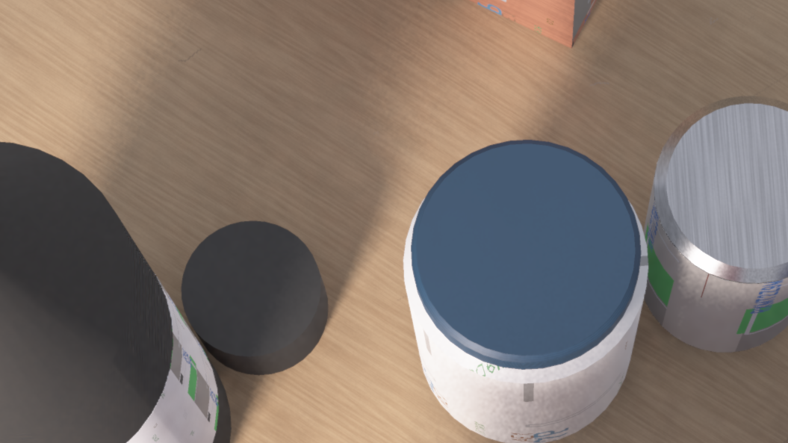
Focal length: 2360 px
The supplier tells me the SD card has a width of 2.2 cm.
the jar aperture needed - 8 cm
